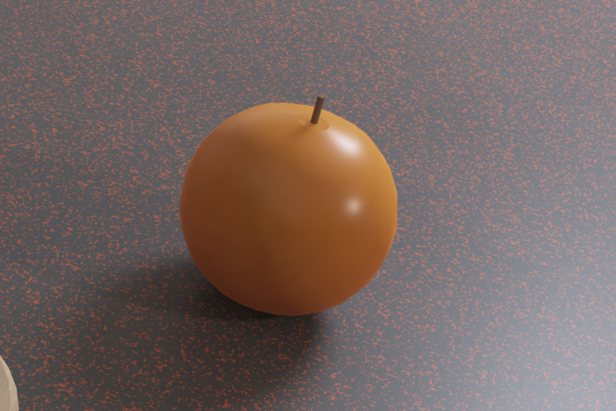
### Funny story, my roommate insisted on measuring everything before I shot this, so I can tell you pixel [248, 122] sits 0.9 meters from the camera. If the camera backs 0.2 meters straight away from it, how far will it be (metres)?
1.1 meters.

